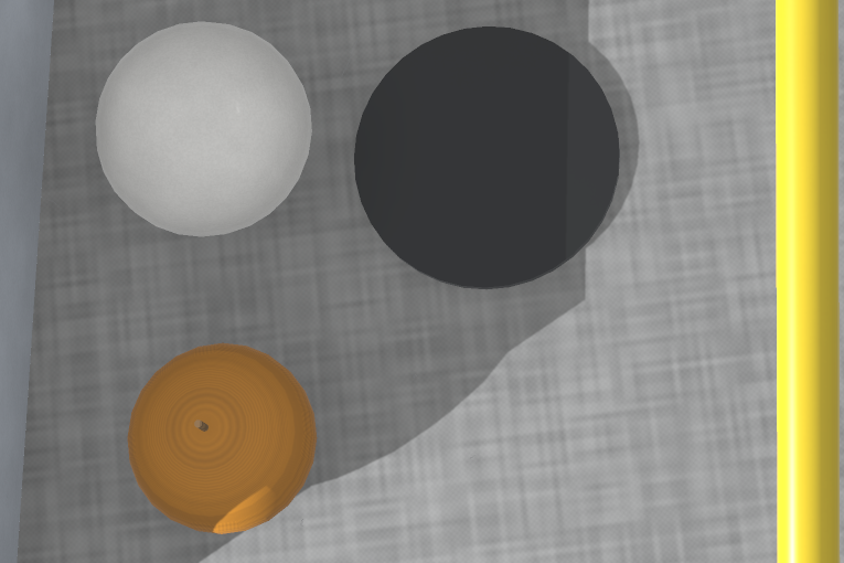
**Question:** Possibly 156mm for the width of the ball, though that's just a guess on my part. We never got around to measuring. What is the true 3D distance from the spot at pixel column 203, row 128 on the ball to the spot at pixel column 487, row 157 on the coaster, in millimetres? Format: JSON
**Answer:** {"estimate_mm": 109}

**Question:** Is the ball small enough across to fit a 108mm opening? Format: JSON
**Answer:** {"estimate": true}

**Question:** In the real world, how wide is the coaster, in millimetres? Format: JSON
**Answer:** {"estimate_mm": 92}

